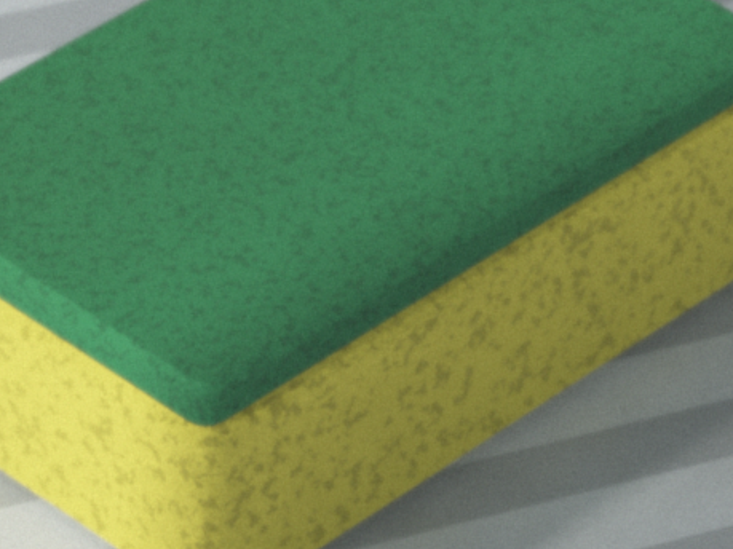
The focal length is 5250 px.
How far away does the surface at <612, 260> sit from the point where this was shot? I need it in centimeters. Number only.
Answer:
57.9
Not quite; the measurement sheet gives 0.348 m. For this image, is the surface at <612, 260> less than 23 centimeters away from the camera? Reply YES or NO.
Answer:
NO
